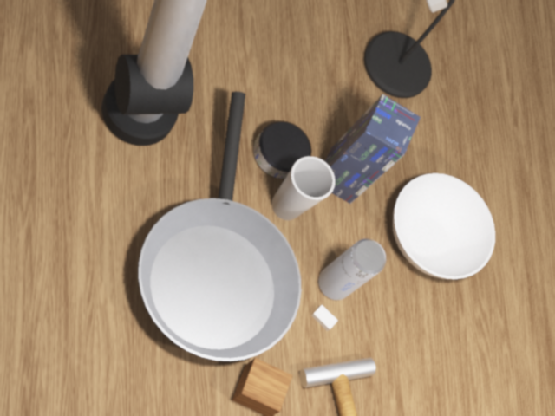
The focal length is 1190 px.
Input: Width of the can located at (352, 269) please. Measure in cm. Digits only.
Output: 5
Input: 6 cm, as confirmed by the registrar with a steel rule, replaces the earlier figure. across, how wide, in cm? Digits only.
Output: 6
